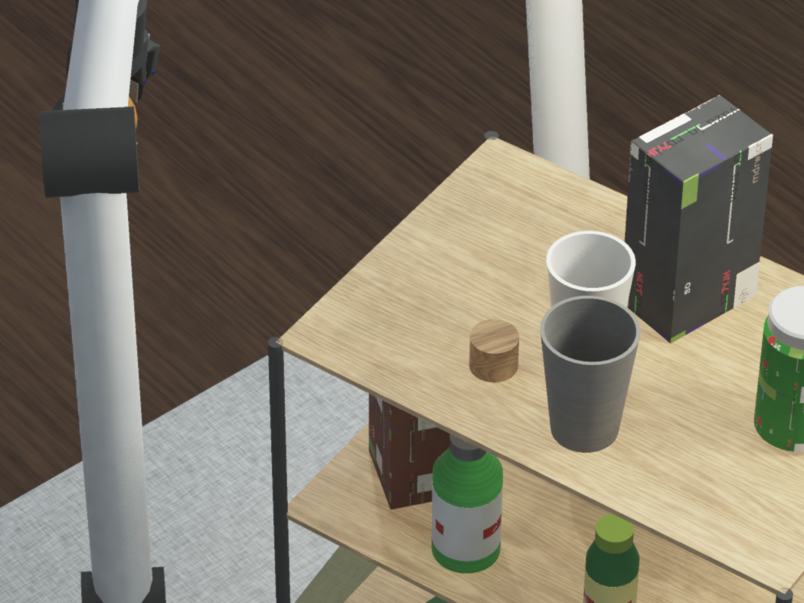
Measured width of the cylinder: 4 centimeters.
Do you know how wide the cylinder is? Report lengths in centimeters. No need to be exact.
4 centimeters.
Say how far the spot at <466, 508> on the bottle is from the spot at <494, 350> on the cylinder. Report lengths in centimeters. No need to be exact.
16 centimeters.
